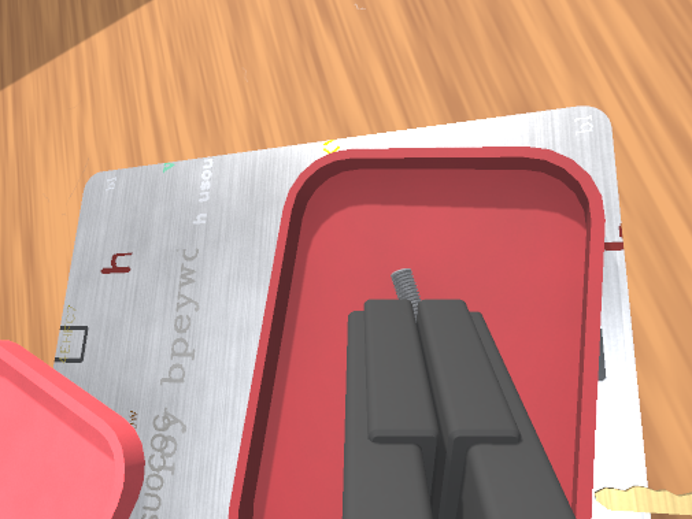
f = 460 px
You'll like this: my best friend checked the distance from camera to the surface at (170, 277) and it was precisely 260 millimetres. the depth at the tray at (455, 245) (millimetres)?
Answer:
206 millimetres
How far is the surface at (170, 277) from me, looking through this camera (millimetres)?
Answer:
260 millimetres
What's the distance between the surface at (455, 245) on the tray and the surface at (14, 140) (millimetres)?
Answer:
326 millimetres
